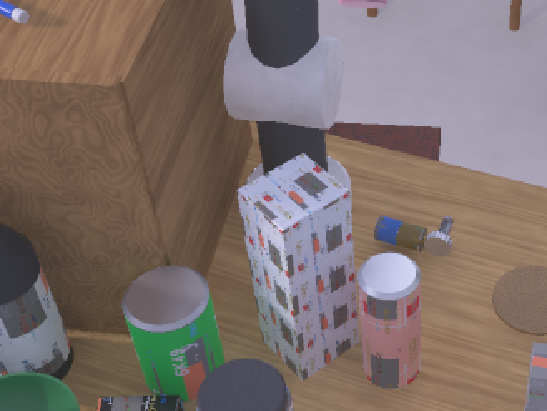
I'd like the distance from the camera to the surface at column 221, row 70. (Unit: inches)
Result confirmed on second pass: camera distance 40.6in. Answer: 40.6in
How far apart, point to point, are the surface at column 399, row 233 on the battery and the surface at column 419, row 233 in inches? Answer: about 0.8in
